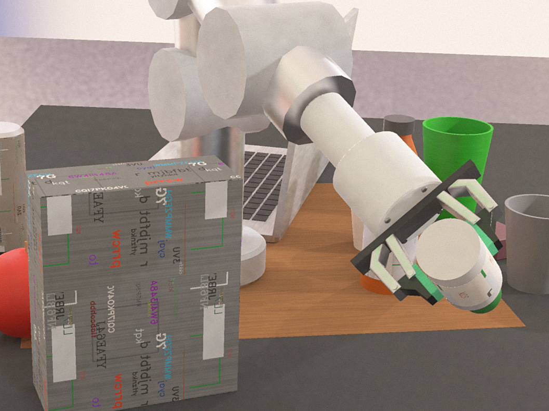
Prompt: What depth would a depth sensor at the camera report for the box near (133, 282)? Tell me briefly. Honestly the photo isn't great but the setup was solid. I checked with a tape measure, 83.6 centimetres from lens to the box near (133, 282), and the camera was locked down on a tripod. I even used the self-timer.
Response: It's 83.6 centimetres, as stated.

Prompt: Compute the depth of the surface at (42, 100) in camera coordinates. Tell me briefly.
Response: The depth is 442.7 centimetres.

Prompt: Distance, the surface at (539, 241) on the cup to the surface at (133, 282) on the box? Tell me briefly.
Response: It comes to 44.8 centimetres.

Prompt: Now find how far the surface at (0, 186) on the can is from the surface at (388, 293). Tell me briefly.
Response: It comes to 41.4 centimetres.

